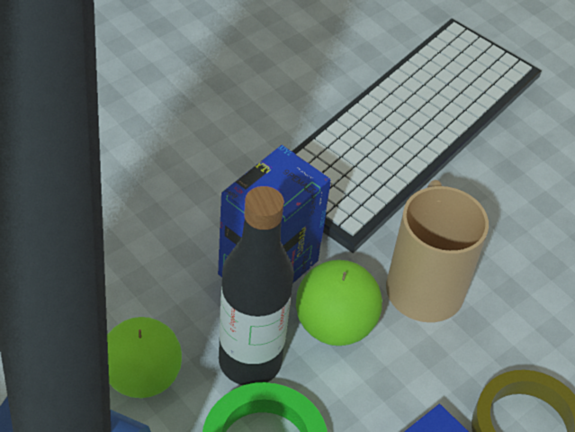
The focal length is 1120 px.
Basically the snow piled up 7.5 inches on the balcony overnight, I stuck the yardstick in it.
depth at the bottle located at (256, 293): 36 inches
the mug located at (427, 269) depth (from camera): 40.2 inches
